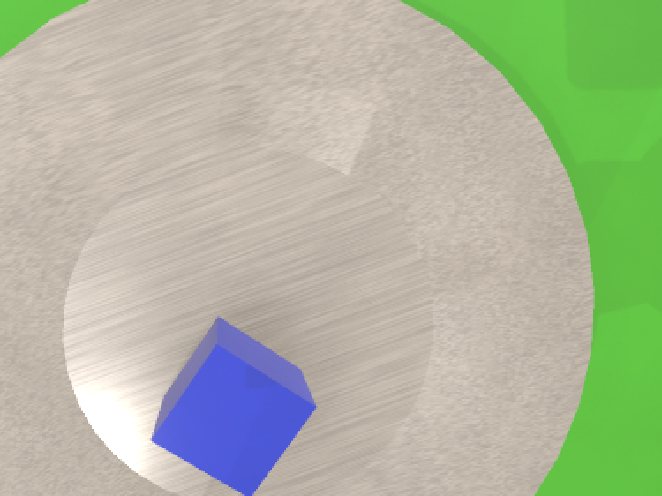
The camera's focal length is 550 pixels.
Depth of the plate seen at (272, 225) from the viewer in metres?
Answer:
0.2
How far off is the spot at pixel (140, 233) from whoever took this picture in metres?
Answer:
0.191
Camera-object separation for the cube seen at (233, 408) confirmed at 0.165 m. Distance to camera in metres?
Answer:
0.165
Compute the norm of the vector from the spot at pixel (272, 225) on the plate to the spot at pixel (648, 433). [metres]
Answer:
0.181
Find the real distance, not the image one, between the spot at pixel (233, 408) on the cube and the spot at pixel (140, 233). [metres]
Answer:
0.071
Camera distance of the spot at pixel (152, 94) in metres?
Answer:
0.18
